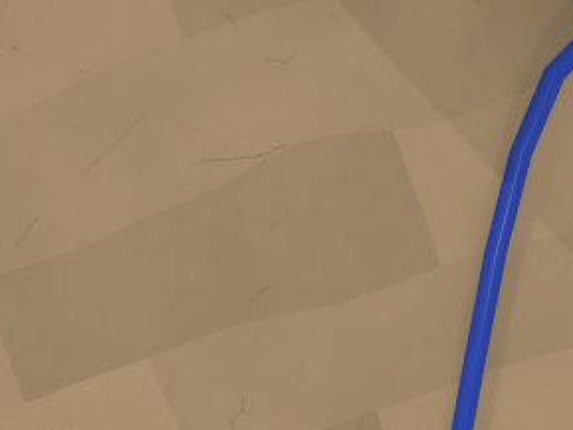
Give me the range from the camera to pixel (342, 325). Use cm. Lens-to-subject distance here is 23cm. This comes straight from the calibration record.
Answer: 23 cm
